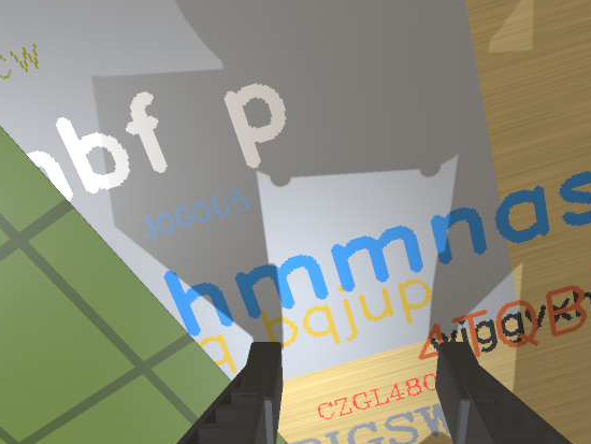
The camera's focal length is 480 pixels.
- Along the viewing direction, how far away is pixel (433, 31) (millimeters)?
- 121 millimetres.
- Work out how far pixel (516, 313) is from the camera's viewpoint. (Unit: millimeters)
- 149 millimetres.
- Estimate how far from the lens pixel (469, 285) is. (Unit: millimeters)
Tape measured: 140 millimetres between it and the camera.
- 140 millimetres.
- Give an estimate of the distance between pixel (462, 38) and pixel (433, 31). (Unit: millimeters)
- 8 millimetres.
